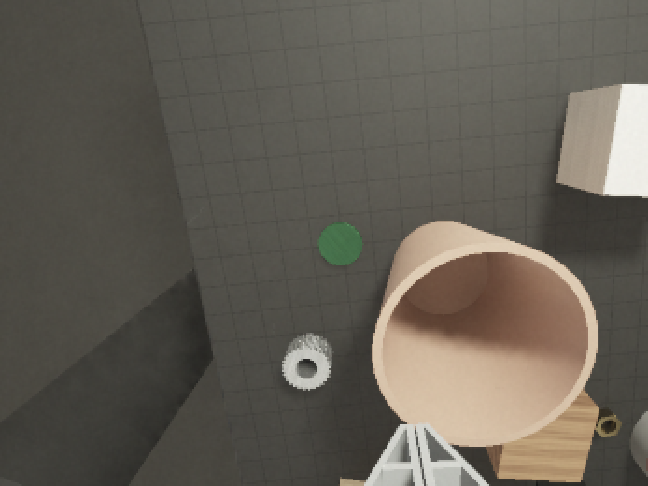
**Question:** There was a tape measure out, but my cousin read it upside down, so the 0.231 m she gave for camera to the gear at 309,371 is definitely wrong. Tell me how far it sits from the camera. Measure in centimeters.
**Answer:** 21.8 cm

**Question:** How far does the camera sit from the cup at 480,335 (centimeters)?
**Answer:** 18.2 cm

